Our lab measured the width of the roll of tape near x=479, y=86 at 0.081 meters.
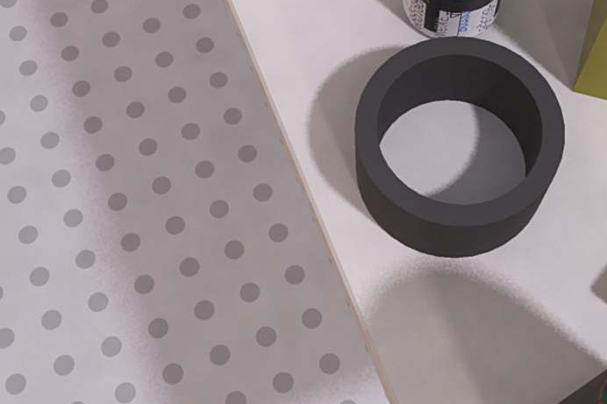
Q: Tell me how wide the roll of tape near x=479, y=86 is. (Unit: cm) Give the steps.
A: Actual size = 8.1 cm (given)
There's nothing to calculate: the width is 8.1 cm.
